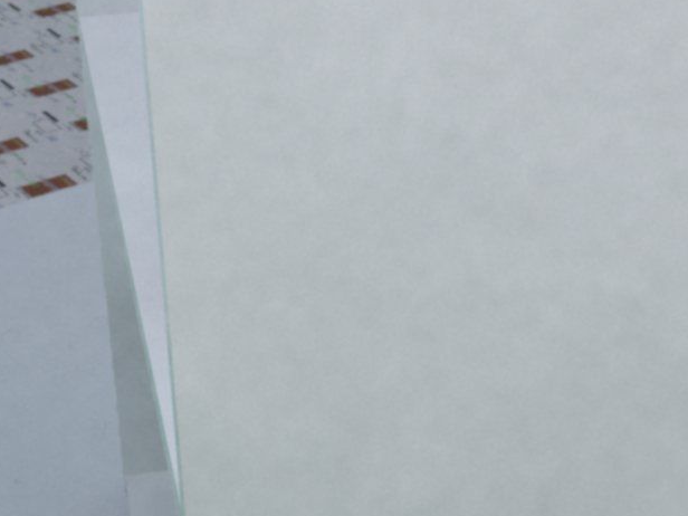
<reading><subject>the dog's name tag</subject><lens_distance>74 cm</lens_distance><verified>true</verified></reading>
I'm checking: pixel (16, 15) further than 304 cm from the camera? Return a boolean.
True
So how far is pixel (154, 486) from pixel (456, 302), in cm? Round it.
About 59 cm.
